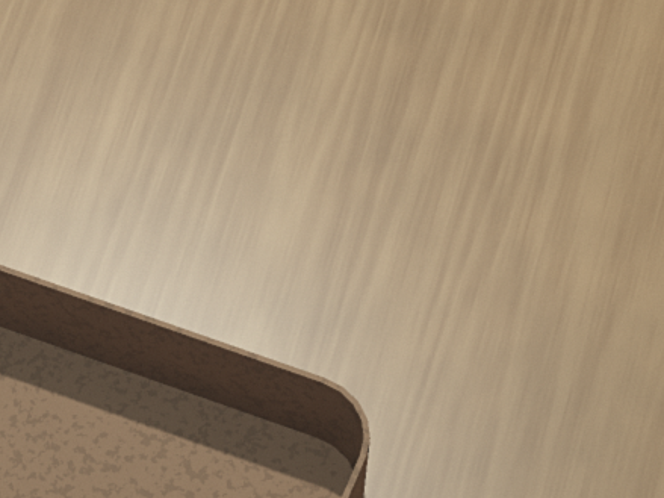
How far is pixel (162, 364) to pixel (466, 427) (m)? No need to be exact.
0.1 meters
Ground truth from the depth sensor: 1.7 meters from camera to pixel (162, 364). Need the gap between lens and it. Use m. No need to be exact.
1.7 meters
